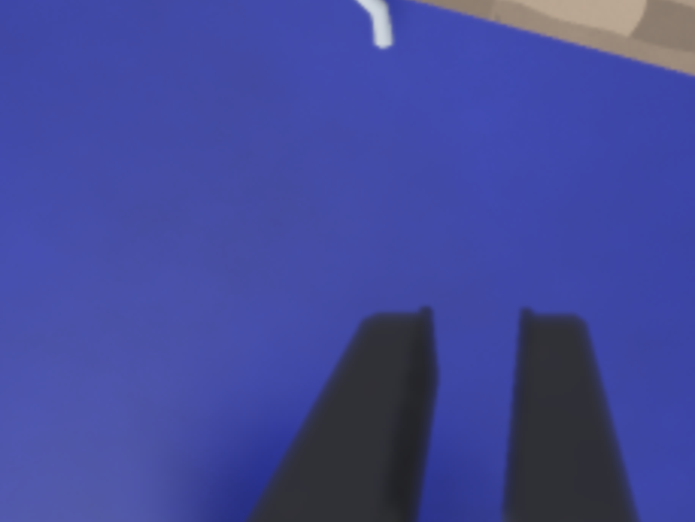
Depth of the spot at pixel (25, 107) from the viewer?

28.6 centimeters

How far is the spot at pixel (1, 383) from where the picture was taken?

34.1 centimeters

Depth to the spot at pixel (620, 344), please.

30.5 centimeters

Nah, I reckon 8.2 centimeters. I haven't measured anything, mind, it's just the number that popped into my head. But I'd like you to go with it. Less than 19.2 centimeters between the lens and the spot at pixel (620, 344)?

no

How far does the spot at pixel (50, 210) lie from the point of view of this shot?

30.3 centimeters

